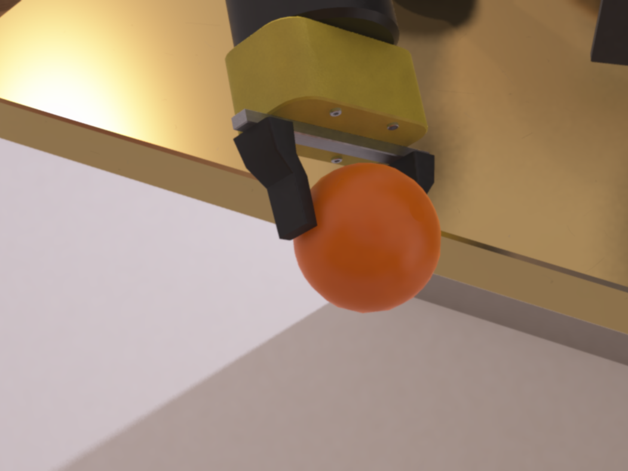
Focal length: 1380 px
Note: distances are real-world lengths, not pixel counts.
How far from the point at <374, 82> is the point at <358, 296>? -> 3.7 inches
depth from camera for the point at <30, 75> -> 32 inches
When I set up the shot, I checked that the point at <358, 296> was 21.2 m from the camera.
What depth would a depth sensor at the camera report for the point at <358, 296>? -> It looks closer to 21.2 inches, so I'd double-check that 21.2 m.
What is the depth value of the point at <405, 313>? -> 76.9 inches
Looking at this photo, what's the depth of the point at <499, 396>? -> 72.2 inches
